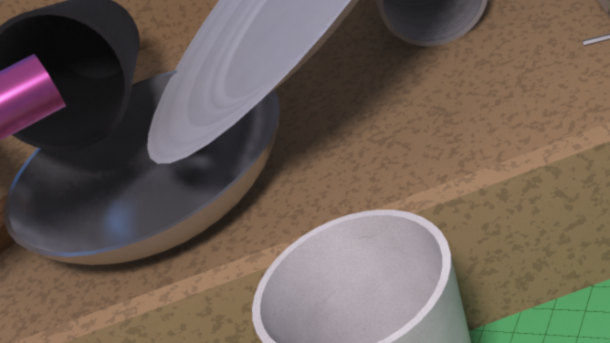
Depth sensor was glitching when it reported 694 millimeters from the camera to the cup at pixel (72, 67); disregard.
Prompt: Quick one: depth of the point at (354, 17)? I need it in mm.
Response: The camera depth at the point at (354, 17) is 731 millimeters.

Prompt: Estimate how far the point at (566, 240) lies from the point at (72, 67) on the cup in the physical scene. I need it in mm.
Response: The point at (72, 67) on the cup and the point at (566, 240) are 384 millimeters apart.

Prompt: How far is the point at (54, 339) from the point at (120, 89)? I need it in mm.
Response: Straight-line distance, the point at (54, 339) to the point at (120, 89): 242 millimeters.

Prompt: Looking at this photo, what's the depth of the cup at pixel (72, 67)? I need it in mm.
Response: Seen from the camera, the cup at pixel (72, 67) lies at a depth of 709 millimeters.

